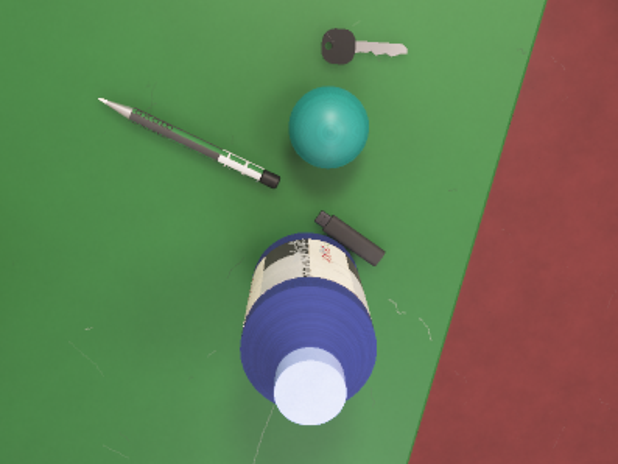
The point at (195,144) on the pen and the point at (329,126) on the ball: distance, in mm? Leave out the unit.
81
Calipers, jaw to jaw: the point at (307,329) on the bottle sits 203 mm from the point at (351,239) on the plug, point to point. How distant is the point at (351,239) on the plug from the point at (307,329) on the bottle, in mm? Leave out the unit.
203
